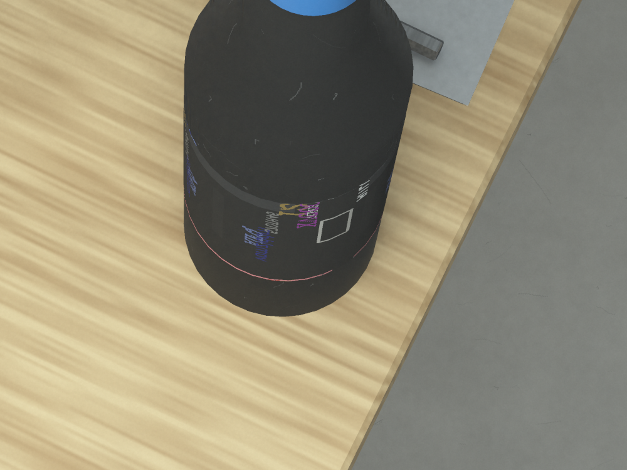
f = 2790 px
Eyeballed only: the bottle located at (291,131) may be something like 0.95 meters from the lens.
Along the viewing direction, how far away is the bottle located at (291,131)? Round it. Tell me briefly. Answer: It's 0.71 meters away.
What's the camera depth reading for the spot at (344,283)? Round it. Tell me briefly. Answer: The camera is 0.84 meters from the spot at (344,283).
